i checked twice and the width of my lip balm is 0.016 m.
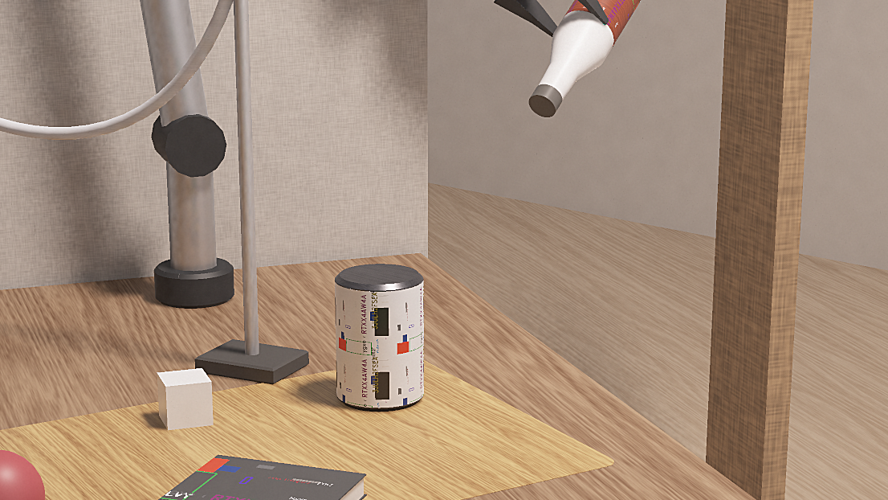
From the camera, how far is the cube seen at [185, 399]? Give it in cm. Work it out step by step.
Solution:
Actual size: about 4.2 cm
Edges: (158, 401), (211, 397)
Size in pixels = sqrt((211 - 158)^2 + (401 - 397)^2) = 53 px
Focal length: about 1870 px
Depth = focal length * actual size / size in pixels = 1870 * 4.2 / 53 = 148.2 cm
